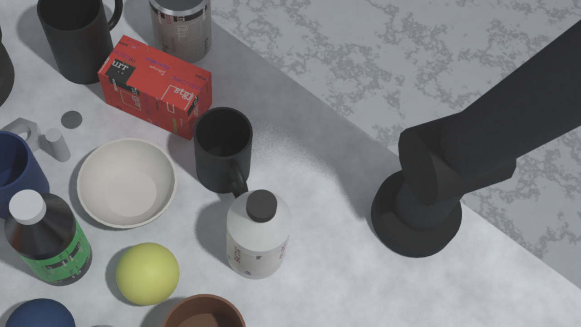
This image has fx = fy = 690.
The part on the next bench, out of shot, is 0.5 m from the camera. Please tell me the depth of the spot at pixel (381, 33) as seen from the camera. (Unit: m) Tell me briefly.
About 1.913 m.
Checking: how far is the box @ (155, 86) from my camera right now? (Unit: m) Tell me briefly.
Around 0.795 m.
